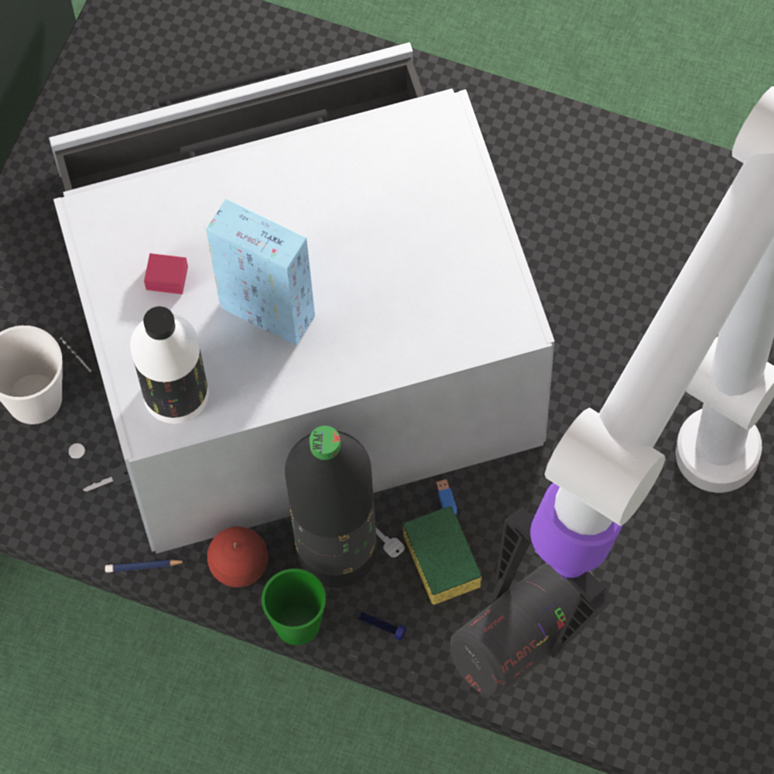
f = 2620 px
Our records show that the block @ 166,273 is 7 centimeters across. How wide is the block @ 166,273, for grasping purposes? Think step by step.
Physical size = 7.0 cm (from the question)
No estimate is needed, so the answer is 7.0 cm.
